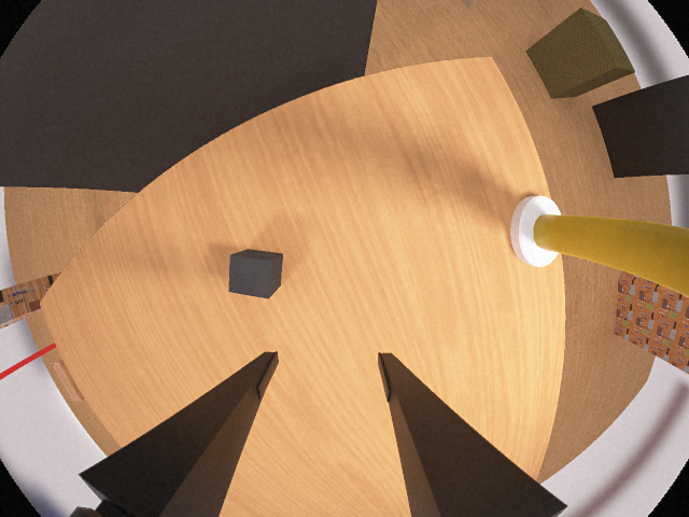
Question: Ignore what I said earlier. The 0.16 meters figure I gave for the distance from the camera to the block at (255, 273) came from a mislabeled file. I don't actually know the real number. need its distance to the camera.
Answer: 0.213 meters

